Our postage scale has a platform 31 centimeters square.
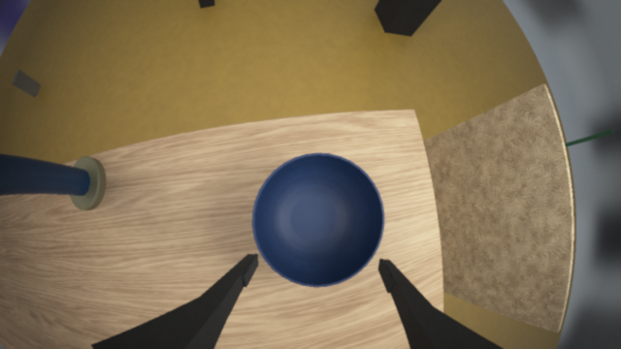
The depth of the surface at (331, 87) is 127 centimeters.
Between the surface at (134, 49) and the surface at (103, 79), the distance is 31 centimeters.
